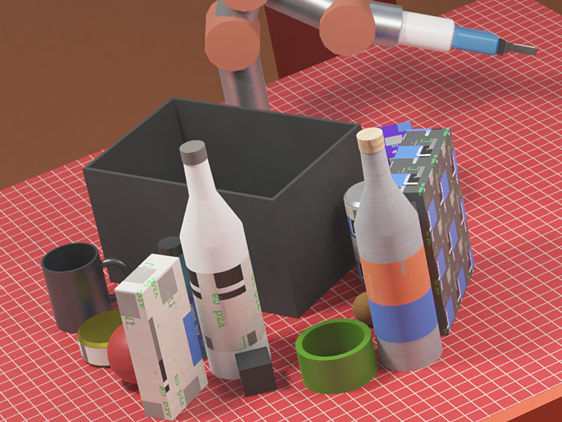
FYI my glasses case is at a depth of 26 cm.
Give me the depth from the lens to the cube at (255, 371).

328 cm

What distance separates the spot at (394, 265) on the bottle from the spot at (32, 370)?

52 cm

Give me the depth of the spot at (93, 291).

348 cm

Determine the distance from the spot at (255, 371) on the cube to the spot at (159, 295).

16 cm

